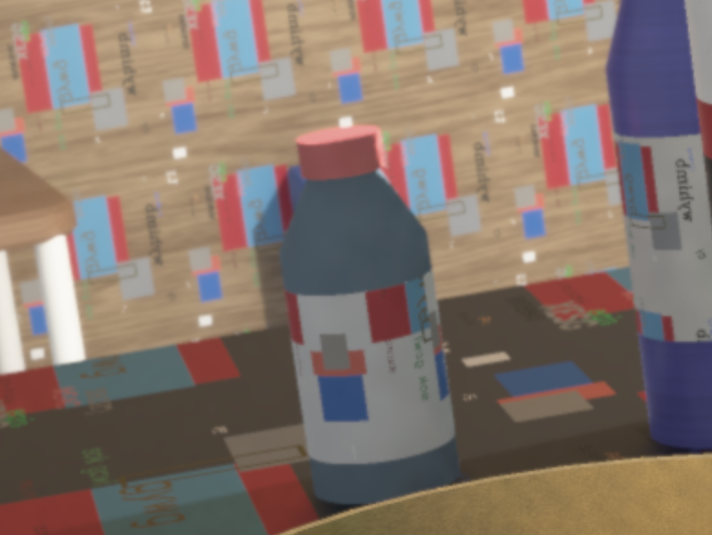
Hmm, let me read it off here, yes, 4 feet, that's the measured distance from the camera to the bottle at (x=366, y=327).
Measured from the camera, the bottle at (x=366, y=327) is 4 feet away.
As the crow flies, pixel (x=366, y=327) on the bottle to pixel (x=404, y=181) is 8 feet.
